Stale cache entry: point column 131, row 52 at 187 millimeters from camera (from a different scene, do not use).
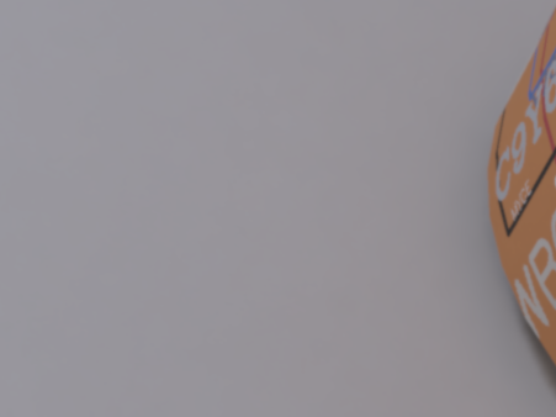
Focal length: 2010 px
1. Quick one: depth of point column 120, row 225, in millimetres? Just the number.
235
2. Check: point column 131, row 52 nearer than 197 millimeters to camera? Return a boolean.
false
